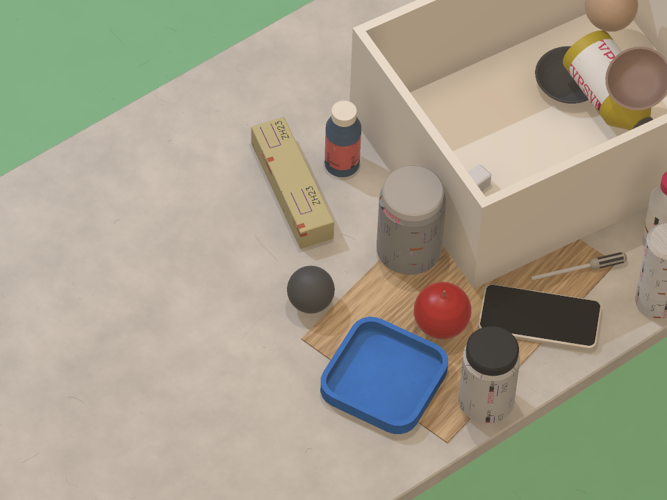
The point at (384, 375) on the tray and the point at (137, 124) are 1.6 feet apart.
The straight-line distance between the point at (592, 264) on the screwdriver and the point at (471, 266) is 0.5 feet.
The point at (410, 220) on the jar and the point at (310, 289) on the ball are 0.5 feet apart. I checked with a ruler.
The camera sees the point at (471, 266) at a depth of 12.4 feet.
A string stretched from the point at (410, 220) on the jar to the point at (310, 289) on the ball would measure 0.5 feet.
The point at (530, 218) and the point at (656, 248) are 0.5 feet apart.
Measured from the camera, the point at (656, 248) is 12.1 feet away.
